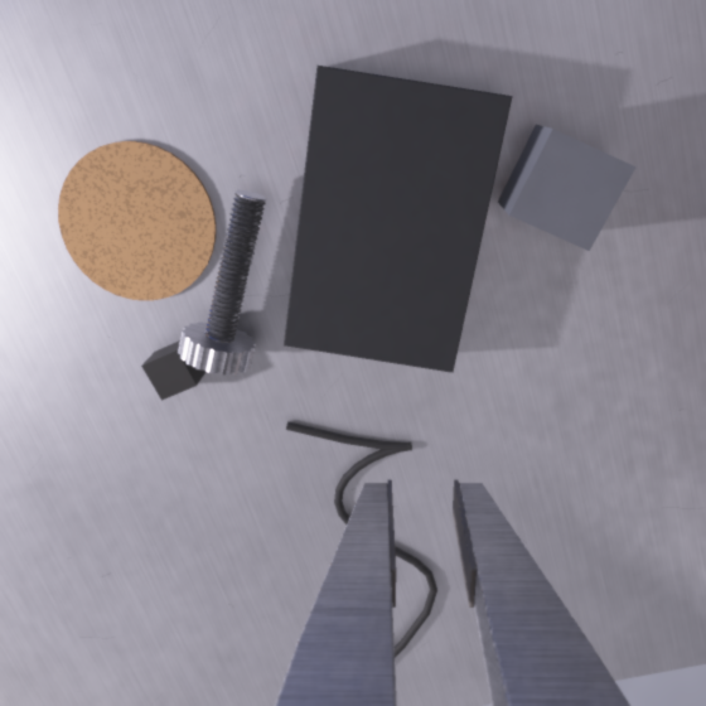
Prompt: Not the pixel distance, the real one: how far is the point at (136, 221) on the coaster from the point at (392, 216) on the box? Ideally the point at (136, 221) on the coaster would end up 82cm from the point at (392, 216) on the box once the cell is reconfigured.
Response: Around 16.9cm

